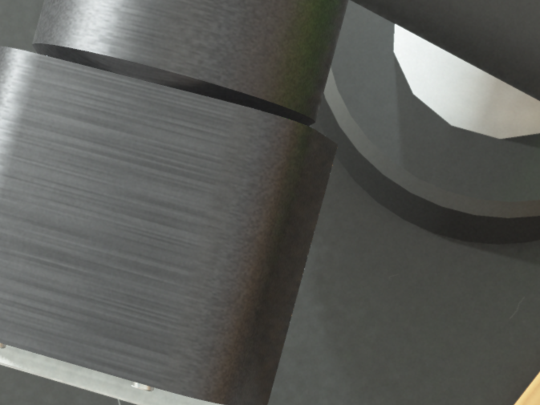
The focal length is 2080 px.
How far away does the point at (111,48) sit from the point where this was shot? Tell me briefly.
Around 17.1 inches.

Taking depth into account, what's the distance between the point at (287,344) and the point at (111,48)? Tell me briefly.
That's roughly 10.2 inches.

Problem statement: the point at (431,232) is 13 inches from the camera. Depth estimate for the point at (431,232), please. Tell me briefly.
The answer is 13 inches.

